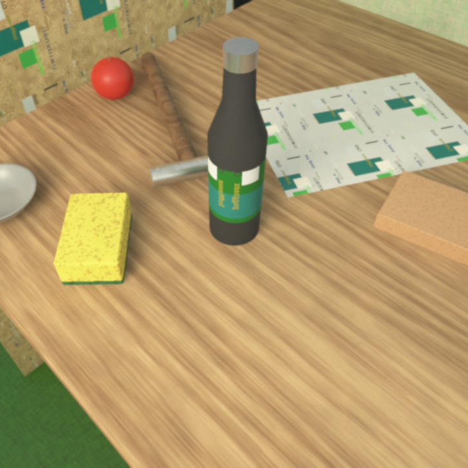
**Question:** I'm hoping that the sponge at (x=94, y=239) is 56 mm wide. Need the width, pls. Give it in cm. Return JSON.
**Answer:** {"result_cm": 7.4}

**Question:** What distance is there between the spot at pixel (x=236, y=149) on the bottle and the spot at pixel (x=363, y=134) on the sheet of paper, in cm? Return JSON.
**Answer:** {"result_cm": 31.1}

